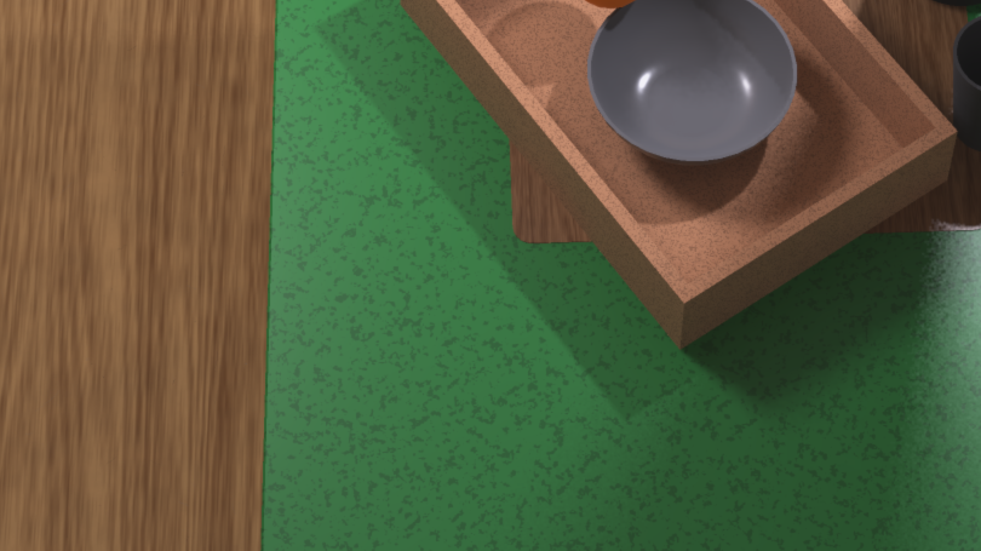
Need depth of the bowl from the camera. about 2.81 m
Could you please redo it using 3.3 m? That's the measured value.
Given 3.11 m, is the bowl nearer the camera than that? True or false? false
